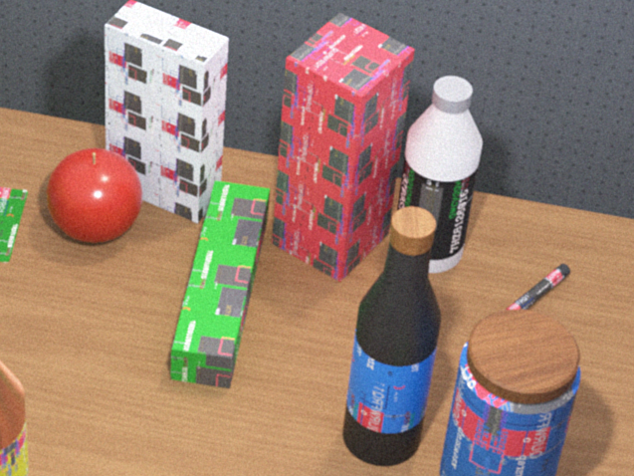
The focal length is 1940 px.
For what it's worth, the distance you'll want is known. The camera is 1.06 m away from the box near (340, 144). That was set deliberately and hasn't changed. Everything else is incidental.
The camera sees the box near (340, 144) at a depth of 1.06 m.
